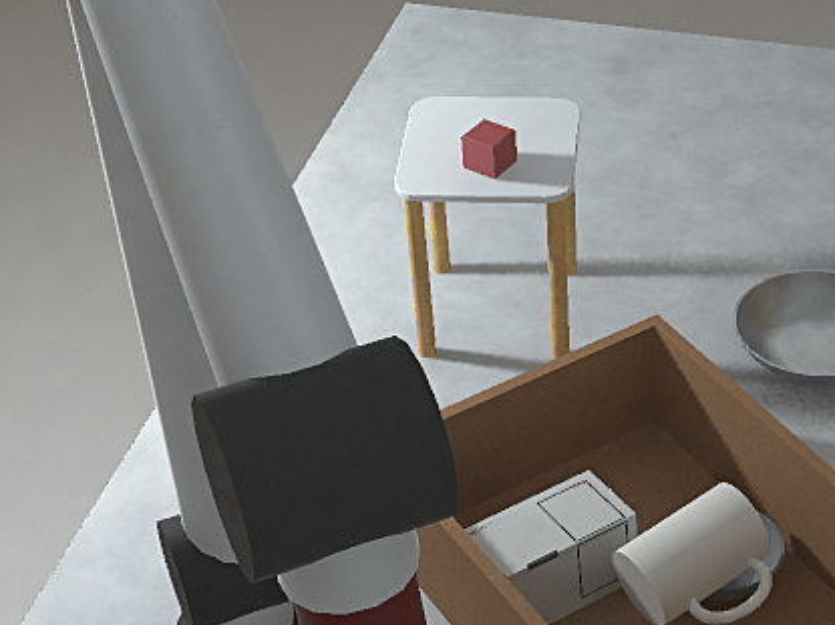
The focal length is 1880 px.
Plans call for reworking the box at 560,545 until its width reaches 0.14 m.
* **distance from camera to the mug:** 1.51 m.
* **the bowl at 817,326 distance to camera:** 1.89 m.
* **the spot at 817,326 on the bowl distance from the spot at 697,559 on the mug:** 0.44 m.
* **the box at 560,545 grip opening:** 0.12 m.
